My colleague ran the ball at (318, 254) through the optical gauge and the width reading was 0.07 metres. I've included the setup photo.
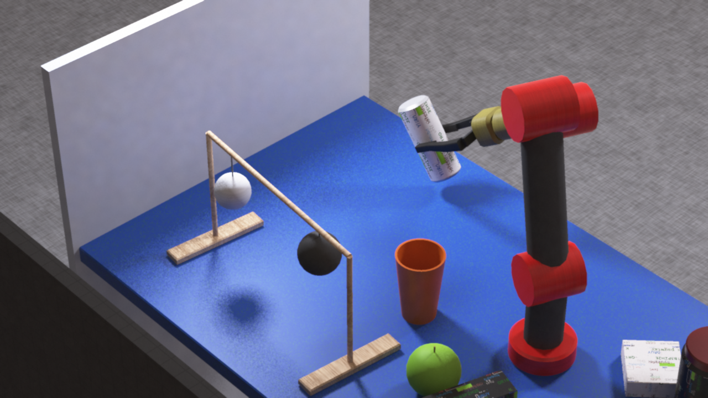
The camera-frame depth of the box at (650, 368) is 2.71 metres.
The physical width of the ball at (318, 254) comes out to 0.07 metres.
